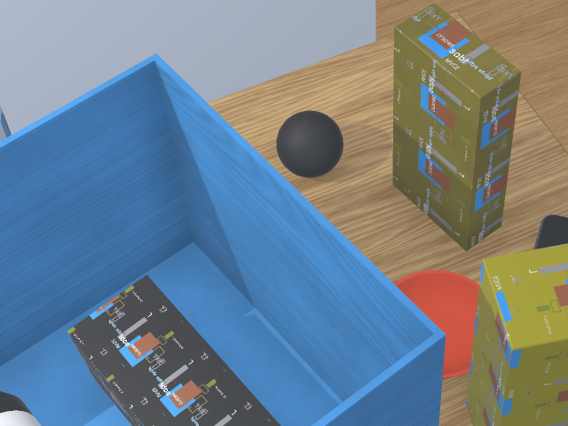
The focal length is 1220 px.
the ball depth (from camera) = 102.1 cm
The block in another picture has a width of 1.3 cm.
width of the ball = 5.6 cm
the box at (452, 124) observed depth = 91.8 cm
